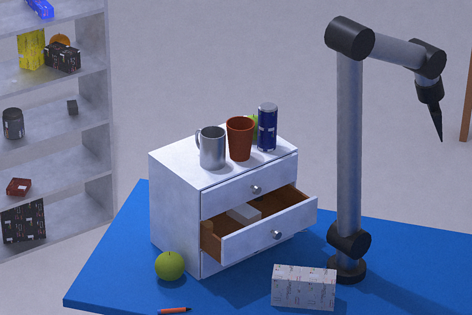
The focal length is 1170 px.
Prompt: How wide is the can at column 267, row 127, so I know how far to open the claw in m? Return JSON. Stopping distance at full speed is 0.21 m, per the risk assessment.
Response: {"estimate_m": 0.05}

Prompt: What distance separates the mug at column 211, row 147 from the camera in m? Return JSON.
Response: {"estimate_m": 3.11}

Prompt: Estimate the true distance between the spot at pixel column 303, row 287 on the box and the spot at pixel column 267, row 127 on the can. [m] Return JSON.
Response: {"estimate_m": 0.45}

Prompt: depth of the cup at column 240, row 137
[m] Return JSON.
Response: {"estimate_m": 3.13}

